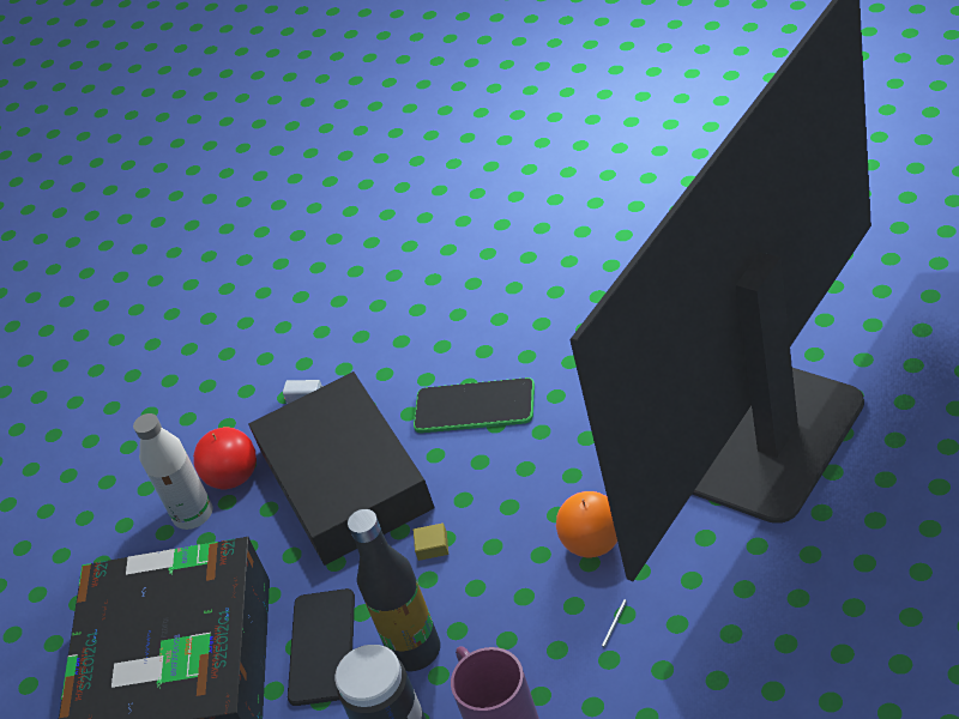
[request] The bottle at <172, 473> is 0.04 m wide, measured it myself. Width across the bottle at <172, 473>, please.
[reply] 0.04 m
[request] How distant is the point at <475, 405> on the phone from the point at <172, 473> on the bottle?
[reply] 0.3 m
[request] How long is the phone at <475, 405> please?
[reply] 0.12 m
